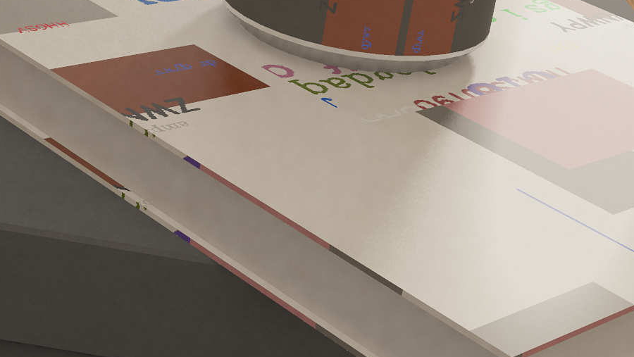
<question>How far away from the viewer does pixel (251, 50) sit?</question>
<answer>About 282 mm</answer>
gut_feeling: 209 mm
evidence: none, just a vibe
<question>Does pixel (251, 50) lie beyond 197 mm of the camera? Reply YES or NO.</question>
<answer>YES</answer>
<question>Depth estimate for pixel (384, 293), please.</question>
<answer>About 213 mm</answer>
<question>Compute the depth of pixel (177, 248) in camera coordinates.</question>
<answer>About 238 mm</answer>
